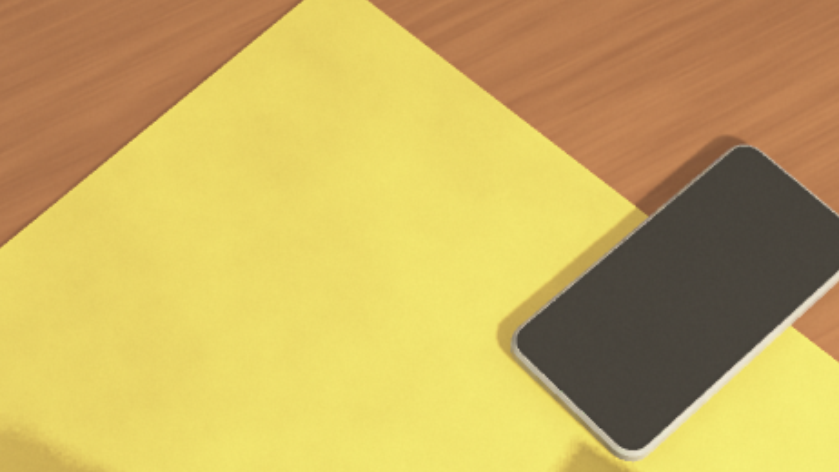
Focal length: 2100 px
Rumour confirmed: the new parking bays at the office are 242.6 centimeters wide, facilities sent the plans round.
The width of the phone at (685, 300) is 7.7 centimeters.
